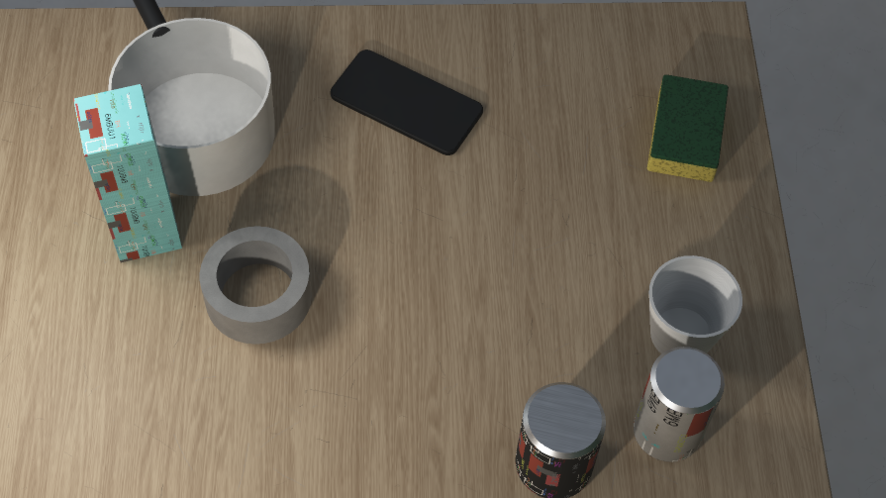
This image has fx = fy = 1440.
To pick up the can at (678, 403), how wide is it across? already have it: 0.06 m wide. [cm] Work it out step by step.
Actual size = 6.0 cm (your figure)
So the width is 6.0 cm.
